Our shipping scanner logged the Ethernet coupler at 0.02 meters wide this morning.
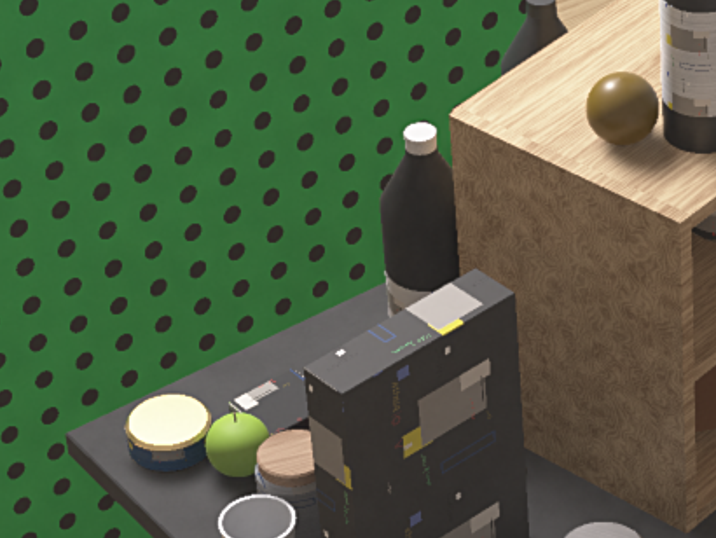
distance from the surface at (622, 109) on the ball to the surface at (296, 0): 0.8 meters
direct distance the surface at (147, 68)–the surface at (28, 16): 0.2 meters
